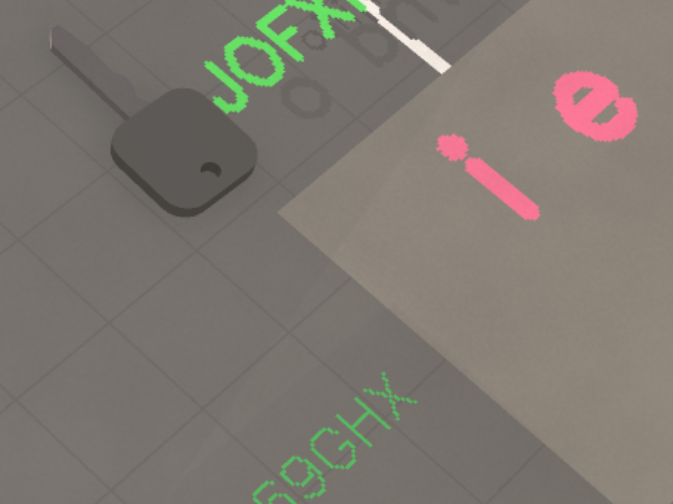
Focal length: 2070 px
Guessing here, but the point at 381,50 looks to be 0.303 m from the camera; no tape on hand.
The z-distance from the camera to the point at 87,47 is 0.399 m.
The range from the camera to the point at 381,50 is 0.418 m.
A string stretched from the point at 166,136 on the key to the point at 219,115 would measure 0.012 m.
